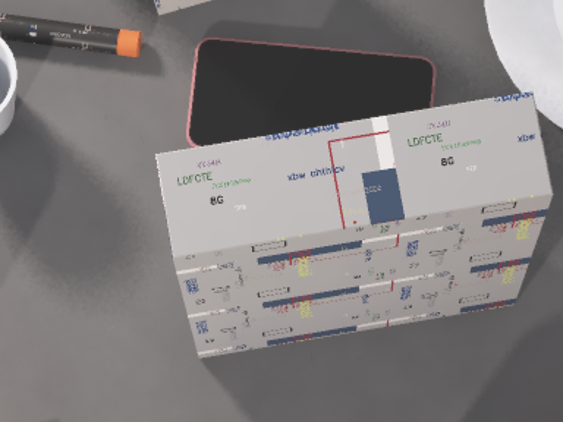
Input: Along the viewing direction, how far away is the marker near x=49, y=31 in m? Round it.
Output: 1.8 meters.
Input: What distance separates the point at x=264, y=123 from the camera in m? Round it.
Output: 1.8 meters.
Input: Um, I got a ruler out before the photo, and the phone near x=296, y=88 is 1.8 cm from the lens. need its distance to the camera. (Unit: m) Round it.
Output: Roughly 1.8 meters. The 1.8 cm figure must have the wrong number or unit.
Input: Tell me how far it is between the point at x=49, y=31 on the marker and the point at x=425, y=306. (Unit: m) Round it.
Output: 0.3 meters.
